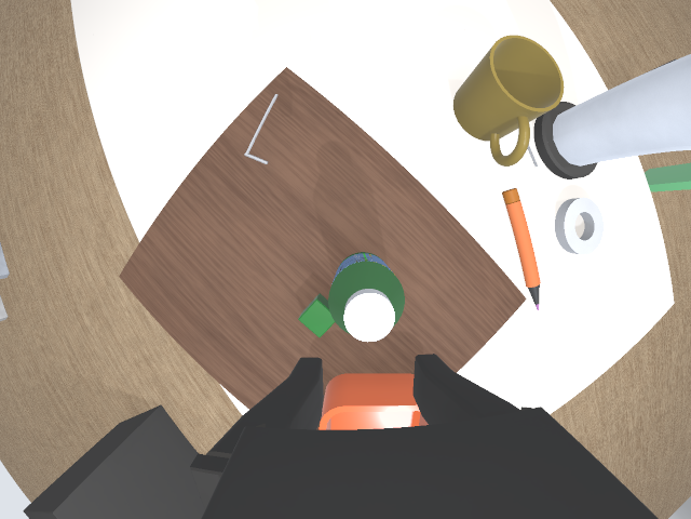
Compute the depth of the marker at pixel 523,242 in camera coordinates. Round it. 30 centimeters
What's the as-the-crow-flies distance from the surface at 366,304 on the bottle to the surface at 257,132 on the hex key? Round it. 22 centimeters
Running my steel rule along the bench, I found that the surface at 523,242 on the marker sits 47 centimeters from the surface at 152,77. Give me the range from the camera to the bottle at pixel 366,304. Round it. 19 centimeters
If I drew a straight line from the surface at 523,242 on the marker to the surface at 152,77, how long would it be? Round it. 47 centimeters
